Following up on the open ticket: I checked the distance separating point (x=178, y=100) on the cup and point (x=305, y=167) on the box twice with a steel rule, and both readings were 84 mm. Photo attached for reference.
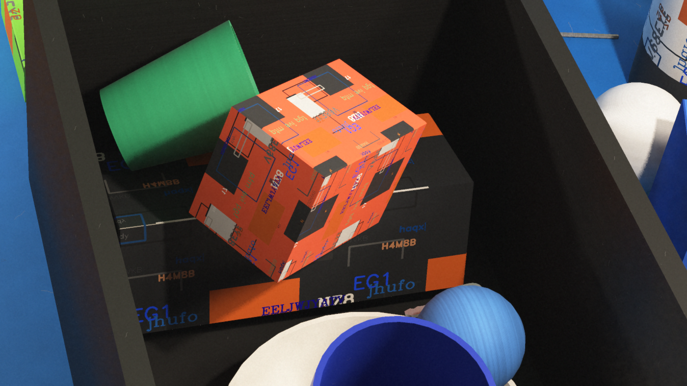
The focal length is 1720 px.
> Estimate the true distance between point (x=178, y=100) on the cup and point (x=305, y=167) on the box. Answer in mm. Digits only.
84
